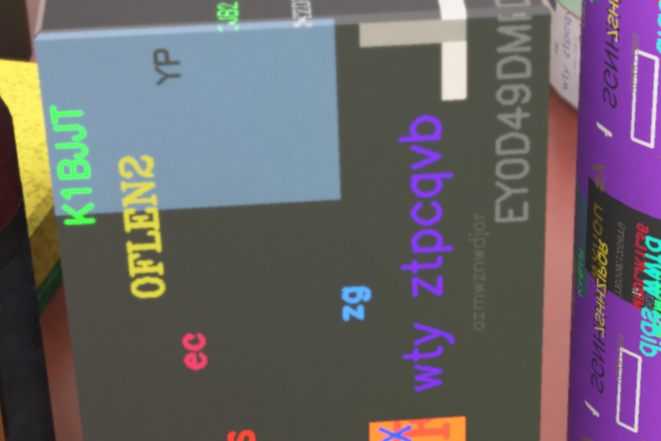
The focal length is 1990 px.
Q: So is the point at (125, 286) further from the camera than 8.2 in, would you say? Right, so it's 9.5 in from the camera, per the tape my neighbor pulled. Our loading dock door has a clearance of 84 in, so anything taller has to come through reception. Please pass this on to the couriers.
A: Yes.
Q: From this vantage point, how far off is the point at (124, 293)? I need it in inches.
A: 9.5
